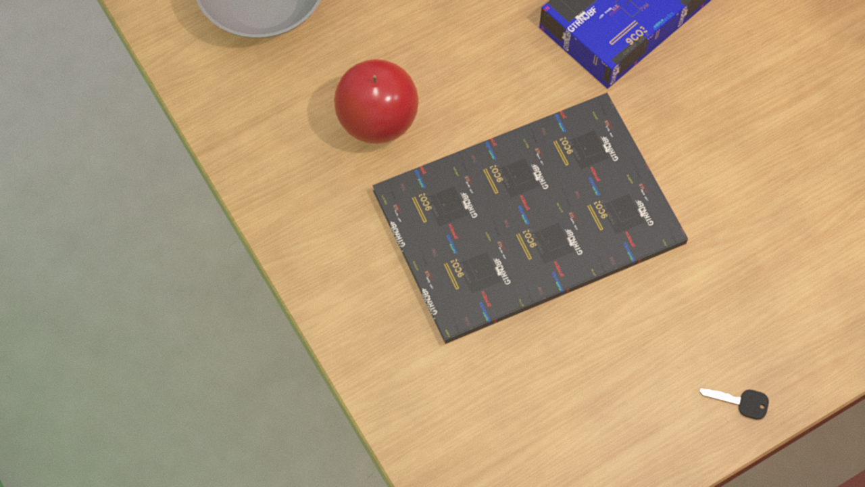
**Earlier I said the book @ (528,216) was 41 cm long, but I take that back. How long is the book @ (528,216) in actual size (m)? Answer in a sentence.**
It comes to about 0.24 m.

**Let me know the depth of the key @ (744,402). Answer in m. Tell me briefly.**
1.32 m.

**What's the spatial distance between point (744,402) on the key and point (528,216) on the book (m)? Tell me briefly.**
Close to 0.25 m.

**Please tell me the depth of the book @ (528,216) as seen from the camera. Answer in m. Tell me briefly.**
Maybe 1.38 m.

